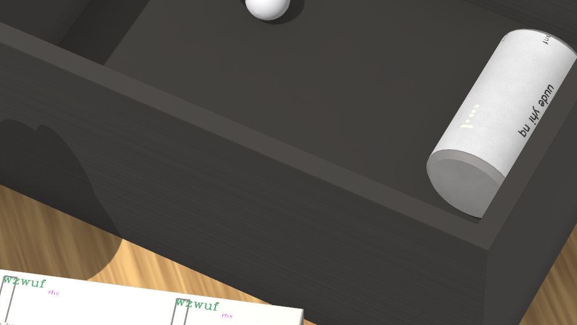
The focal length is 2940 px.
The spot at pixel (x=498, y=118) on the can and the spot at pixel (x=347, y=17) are 18 cm apart.
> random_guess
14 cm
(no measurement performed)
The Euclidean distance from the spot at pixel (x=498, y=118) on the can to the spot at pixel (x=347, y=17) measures 18 cm.
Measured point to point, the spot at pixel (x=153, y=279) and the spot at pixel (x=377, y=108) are 20 cm apart.
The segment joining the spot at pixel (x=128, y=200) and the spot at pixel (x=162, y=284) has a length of 6 cm.
